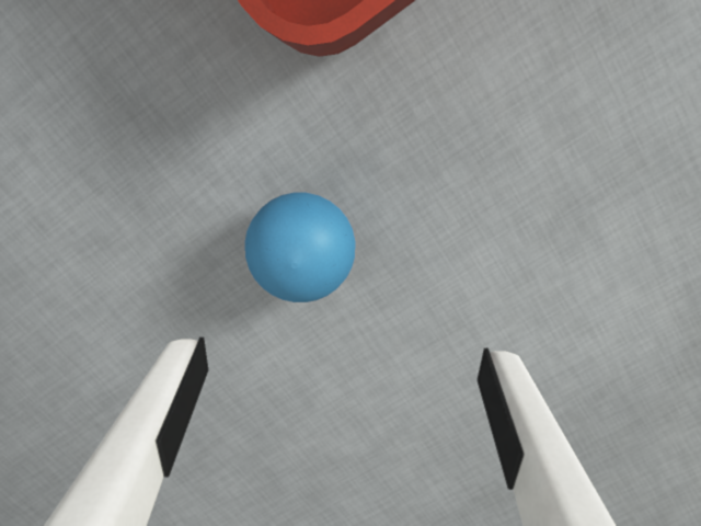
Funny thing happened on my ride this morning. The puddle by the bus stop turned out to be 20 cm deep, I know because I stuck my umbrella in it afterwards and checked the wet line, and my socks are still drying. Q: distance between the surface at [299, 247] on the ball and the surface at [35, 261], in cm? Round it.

about 12 cm

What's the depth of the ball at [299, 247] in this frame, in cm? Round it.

about 16 cm

